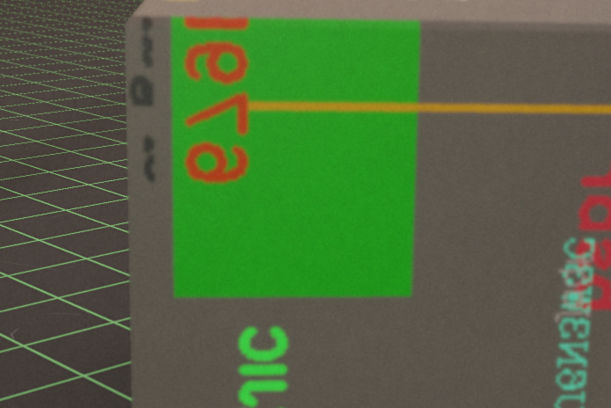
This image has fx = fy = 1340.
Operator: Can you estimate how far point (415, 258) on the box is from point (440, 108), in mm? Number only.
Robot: 17
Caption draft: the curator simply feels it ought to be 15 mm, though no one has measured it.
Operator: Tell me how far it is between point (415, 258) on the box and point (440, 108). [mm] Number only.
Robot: 17
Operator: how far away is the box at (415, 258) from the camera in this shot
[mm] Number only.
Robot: 145
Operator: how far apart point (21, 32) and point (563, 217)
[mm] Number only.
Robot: 594
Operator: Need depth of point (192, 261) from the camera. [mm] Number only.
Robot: 144
